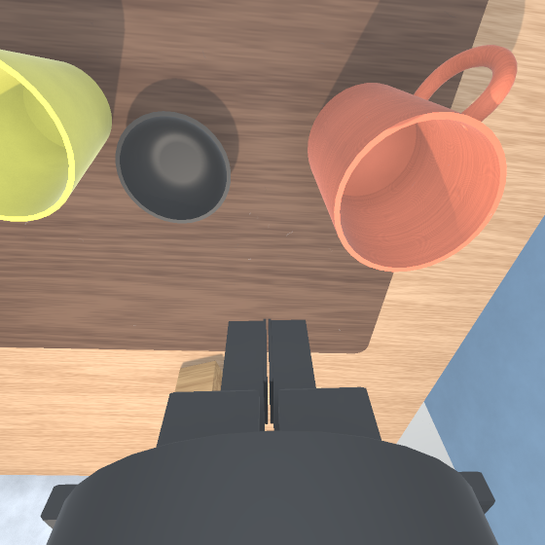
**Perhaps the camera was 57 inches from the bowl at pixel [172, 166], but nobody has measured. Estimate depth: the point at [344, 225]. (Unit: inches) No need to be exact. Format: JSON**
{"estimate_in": 8}

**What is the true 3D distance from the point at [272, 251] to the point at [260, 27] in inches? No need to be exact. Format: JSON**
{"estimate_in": 7}

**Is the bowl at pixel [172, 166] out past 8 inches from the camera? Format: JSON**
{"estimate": true}

